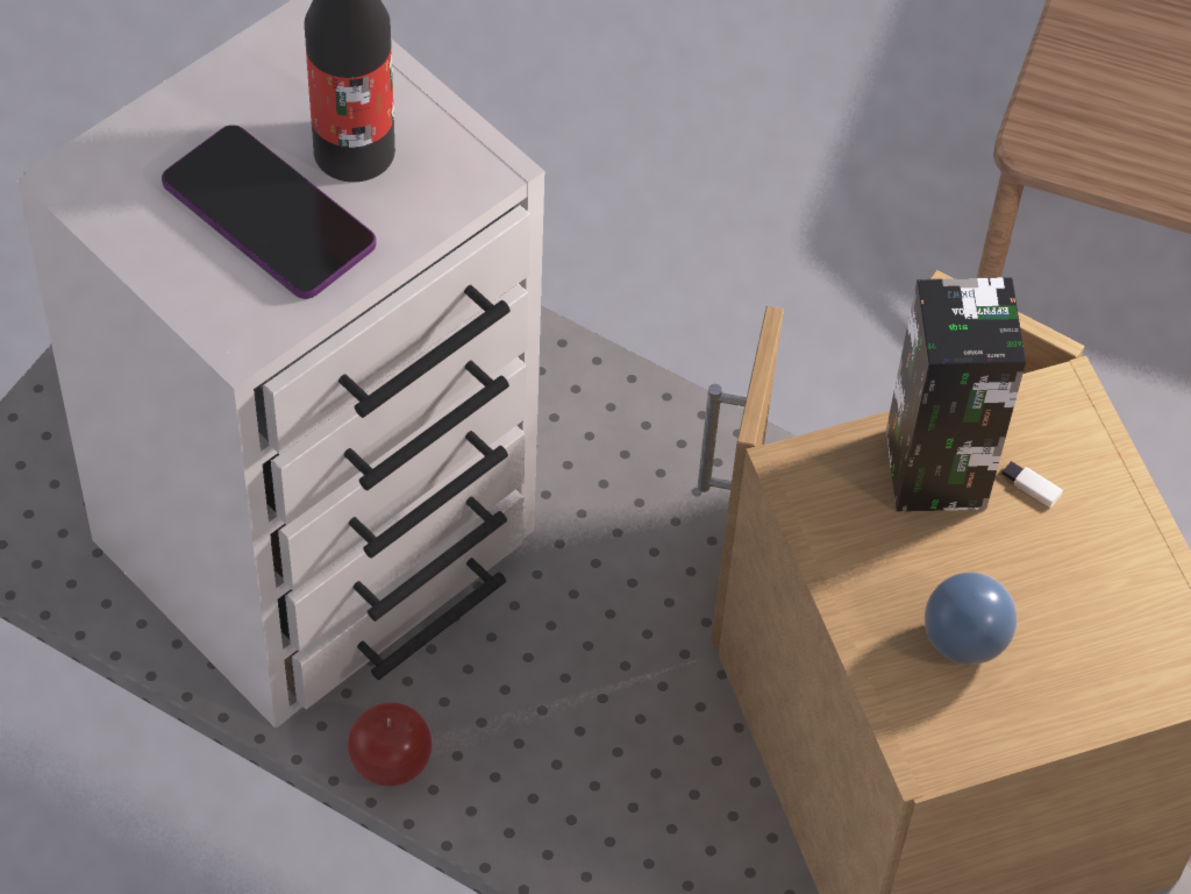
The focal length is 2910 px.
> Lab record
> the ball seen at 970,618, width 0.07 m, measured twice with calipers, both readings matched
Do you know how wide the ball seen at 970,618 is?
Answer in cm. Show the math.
Actual size = 7.0 cm (from the question)
So the width is 7.0 cm.
